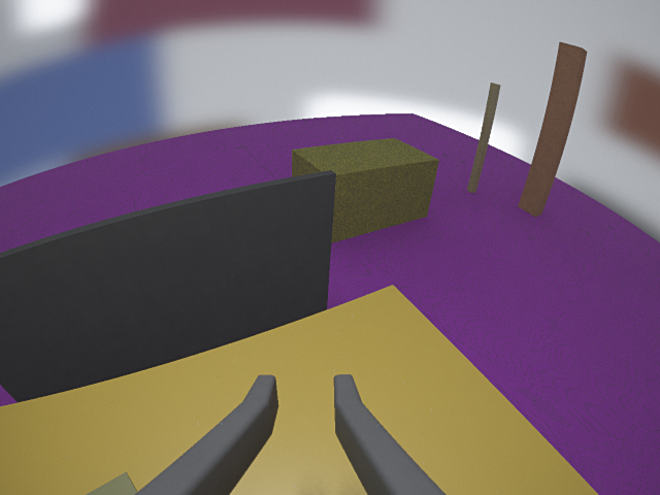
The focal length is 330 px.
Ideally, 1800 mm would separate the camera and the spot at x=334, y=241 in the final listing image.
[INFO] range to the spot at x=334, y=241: 2087 mm
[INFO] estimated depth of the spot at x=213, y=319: 676 mm
